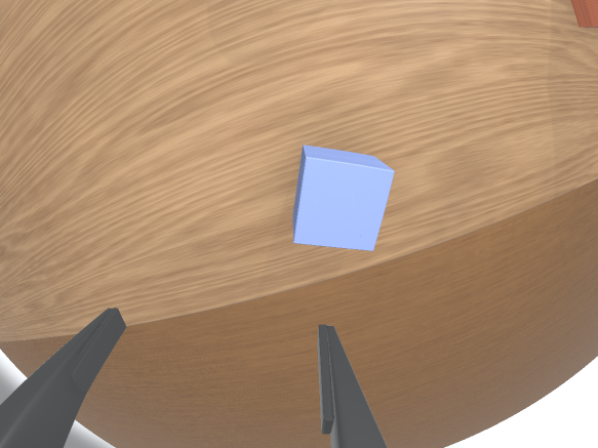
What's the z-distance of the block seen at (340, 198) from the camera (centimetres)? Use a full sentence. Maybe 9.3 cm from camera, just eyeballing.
In camera coordinates, the block seen at (340, 198) has a depth of 10.9 centimetres.
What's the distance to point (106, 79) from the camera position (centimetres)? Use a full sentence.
Point (106, 79) has a depth from the camera of 10.8 centimetres.
